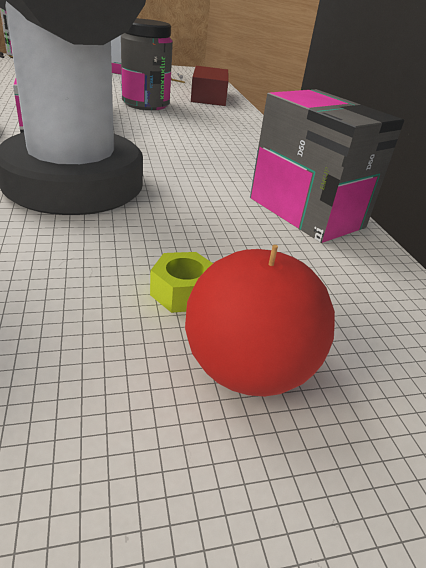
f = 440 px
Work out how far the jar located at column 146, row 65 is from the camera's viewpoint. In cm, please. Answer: 59 centimeters
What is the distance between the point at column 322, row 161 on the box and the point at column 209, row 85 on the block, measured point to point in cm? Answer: 40.6 centimeters
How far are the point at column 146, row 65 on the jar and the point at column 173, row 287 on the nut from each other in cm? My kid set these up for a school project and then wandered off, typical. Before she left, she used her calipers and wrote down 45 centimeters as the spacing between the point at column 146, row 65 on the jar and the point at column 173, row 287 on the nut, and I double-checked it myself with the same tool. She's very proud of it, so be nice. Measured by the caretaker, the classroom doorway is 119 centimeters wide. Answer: 45 centimeters
